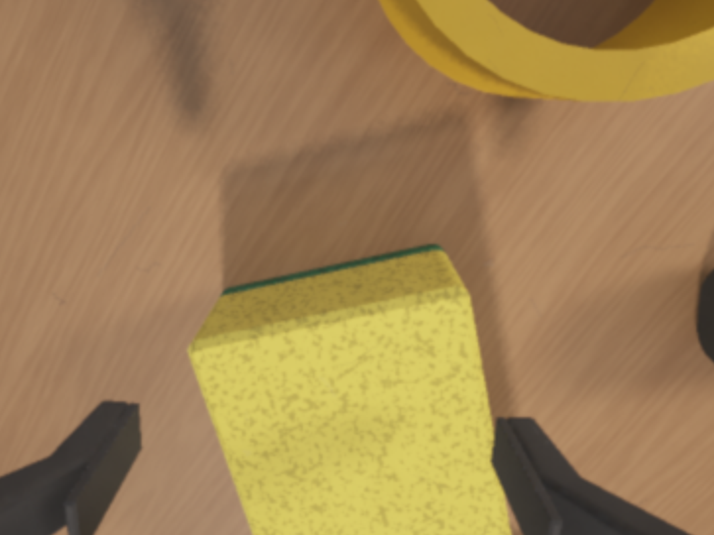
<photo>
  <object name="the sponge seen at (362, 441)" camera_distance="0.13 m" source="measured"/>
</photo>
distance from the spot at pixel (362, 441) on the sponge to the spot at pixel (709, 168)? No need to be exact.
0.12 m
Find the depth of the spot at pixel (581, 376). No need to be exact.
0.17 m
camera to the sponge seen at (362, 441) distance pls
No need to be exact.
0.13 m
